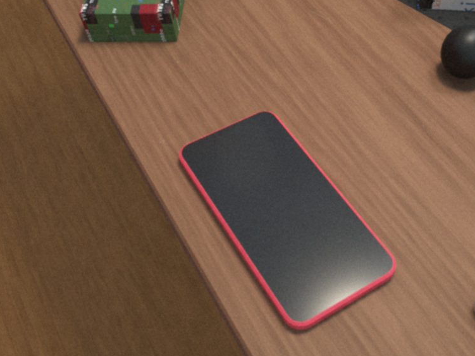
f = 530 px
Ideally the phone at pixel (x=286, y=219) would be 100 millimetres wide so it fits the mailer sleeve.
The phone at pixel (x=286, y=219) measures 78 millimetres across.
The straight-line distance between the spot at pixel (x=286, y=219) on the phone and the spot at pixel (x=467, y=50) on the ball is 187 millimetres.
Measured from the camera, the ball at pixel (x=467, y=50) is 388 millimetres away.
